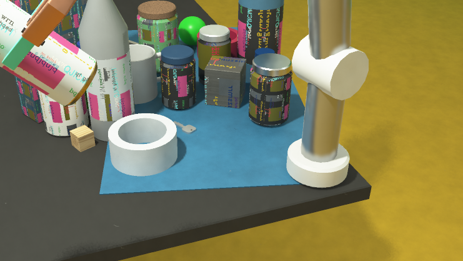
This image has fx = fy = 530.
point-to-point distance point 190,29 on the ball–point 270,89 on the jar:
0.368 m
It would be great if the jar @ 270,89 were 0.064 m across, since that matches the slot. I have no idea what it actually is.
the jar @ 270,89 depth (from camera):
0.881 m
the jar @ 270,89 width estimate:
0.069 m
